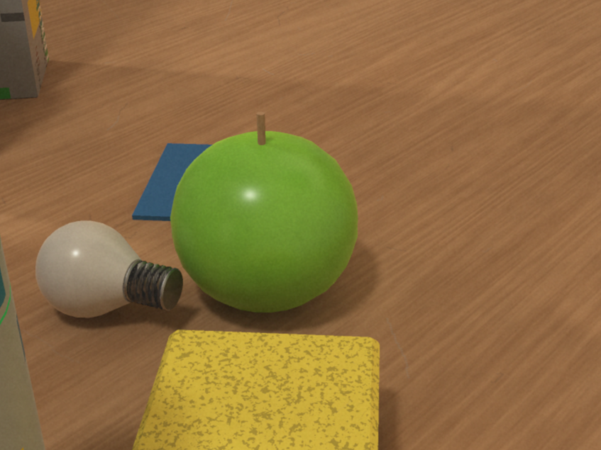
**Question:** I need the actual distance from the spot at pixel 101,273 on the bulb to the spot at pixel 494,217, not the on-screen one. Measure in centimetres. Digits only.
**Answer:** 15.4

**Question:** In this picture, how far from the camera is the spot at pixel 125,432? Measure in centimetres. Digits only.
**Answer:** 26.2

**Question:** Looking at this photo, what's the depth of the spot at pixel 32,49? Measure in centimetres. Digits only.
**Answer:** 46.1

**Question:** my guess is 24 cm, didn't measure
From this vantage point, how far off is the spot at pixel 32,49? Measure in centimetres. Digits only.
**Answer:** 46.1

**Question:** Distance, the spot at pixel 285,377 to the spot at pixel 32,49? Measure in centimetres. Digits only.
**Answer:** 28.3

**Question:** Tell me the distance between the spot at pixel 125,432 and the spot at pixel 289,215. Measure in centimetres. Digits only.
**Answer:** 7.7

